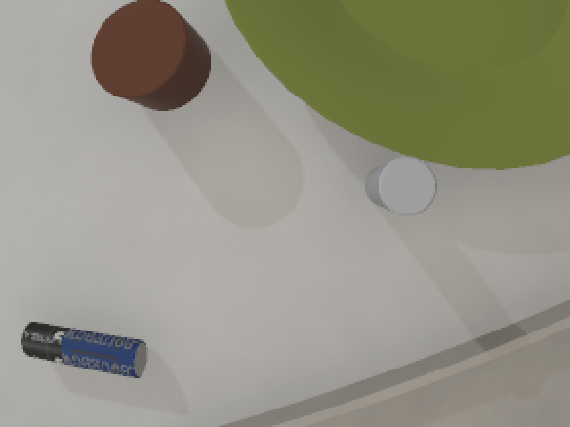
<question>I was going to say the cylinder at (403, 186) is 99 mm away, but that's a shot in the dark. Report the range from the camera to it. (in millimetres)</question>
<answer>Around 133 mm</answer>
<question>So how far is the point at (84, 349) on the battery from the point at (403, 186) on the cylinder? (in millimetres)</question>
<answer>Around 158 mm</answer>
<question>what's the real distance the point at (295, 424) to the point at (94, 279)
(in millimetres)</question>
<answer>Around 118 mm</answer>
